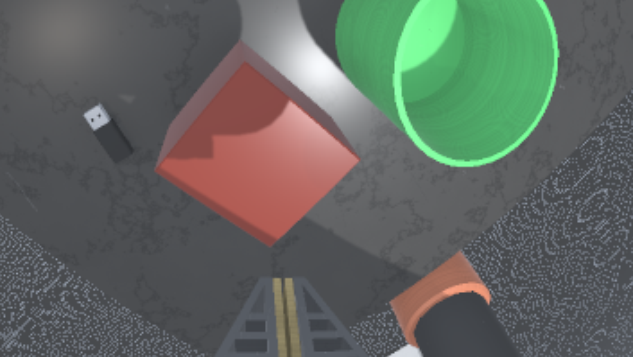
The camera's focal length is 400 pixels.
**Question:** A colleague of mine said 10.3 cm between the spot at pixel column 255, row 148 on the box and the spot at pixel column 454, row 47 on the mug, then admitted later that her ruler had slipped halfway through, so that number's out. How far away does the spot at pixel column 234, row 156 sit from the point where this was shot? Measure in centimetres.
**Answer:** about 17.5 cm

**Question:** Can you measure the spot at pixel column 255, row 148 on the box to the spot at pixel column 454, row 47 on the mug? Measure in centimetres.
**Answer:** about 14.6 cm

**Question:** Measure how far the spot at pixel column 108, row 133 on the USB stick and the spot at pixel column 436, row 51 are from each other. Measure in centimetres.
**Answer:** about 20.6 cm

